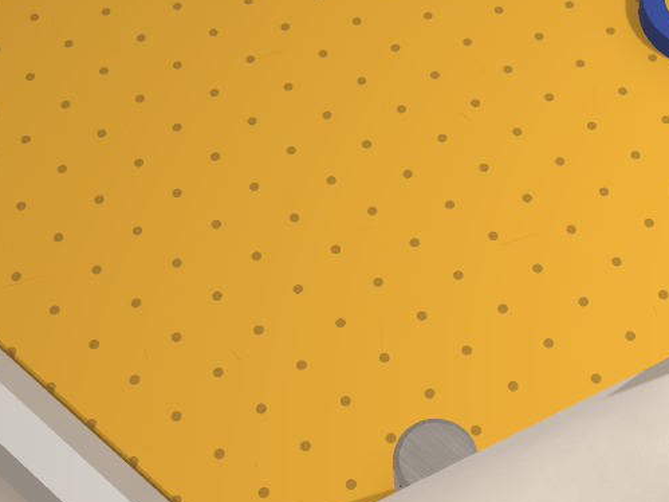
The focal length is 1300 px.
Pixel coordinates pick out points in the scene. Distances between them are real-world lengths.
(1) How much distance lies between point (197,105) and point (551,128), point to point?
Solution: 29.4 cm.
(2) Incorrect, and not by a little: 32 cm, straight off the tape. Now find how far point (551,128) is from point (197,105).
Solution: 32 cm.
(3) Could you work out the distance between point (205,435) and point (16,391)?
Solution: 81.3 cm.
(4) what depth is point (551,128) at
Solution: 115.1 cm.
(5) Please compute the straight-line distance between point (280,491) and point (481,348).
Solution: 19.6 cm.
